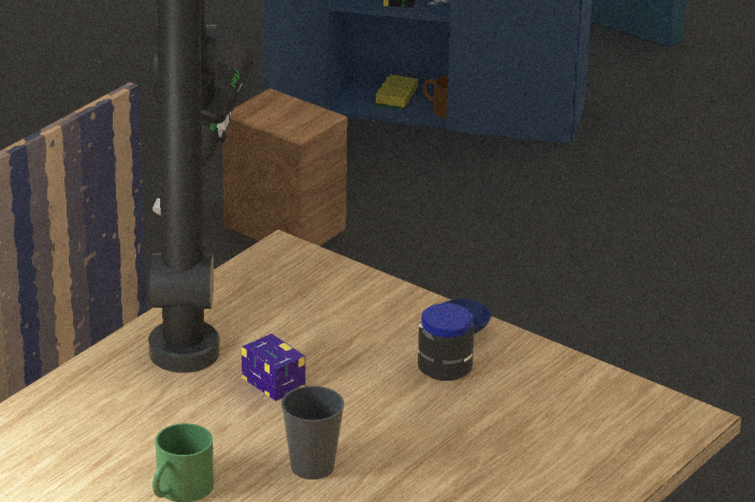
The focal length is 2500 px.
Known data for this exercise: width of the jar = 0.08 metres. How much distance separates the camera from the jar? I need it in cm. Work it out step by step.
Physical size = 8.0 cm (given)
Edge pixels: (419, 342), (473, 342)
Size in the image = 473 − 419 = 54 px
Distance from the camera = focal length × physical size ÷ size in the image = 2500 × 8.0 ÷ 54 = 370.4 cm
